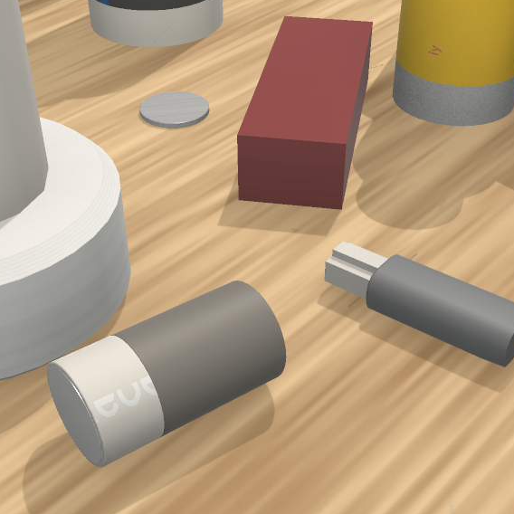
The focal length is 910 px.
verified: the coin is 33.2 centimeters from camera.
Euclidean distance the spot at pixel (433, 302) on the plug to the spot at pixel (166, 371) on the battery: 7.6 centimeters
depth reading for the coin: 33.2 centimeters
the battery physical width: 2.5 centimeters
